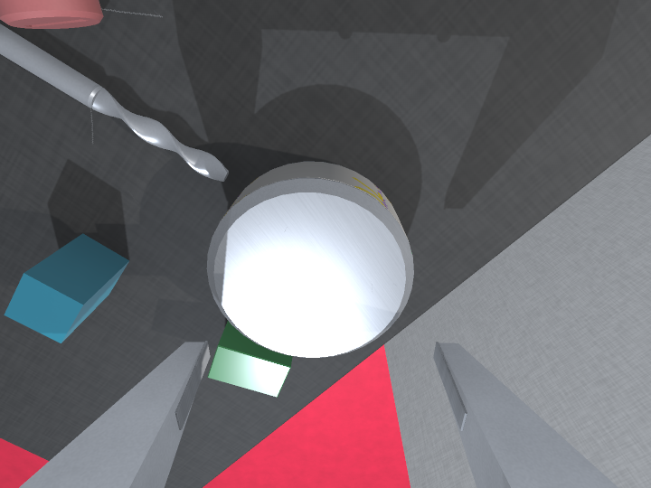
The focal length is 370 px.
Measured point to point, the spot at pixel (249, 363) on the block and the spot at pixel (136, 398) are 63 millimeters apart.
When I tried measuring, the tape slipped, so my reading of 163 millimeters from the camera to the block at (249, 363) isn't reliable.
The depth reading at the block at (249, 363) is 172 millimeters.
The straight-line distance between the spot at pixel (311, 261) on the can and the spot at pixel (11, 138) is 142 millimeters.
